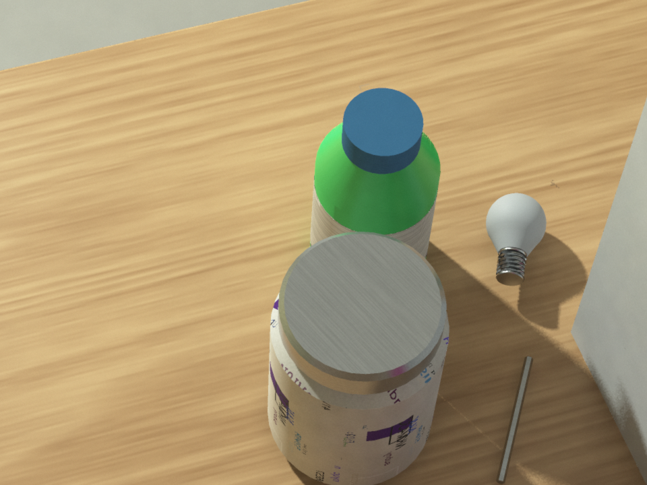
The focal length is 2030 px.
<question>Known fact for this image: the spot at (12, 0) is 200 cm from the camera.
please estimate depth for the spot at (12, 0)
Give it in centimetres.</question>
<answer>200</answer>
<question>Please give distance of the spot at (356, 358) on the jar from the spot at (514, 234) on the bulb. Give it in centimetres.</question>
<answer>14.3</answer>
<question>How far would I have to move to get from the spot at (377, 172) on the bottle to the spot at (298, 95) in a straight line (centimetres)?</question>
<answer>13.7</answer>
